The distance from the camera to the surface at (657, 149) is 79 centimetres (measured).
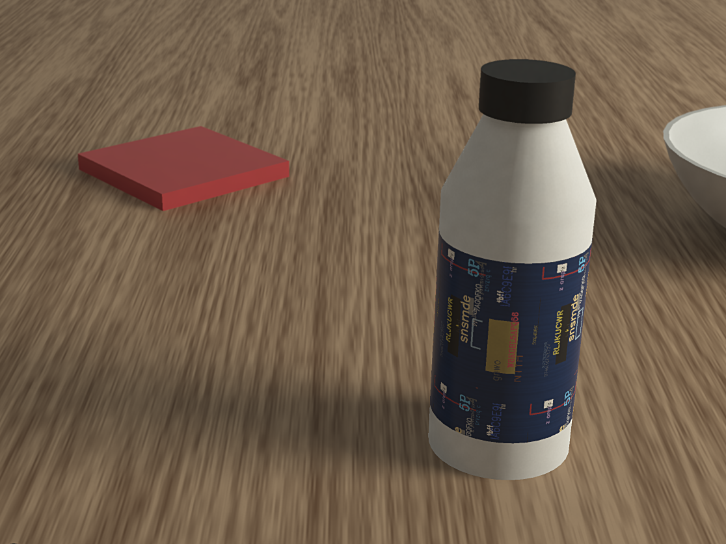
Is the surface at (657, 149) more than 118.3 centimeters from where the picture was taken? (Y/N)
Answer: N.
